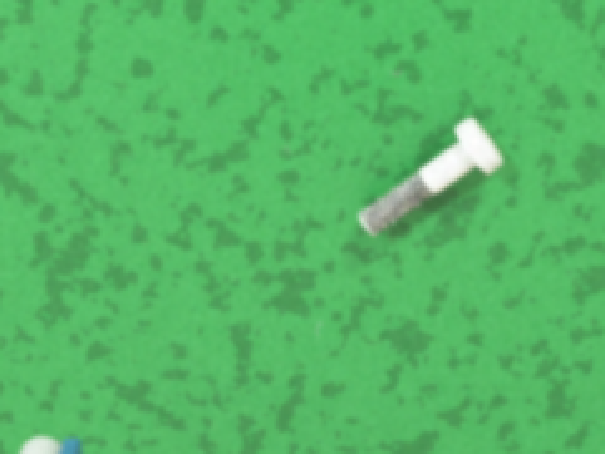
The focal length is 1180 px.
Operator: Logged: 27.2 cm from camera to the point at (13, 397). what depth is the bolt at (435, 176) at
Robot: 24 cm
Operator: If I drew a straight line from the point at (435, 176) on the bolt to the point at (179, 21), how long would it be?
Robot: 6 cm
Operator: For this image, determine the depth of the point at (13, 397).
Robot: 27.2 cm
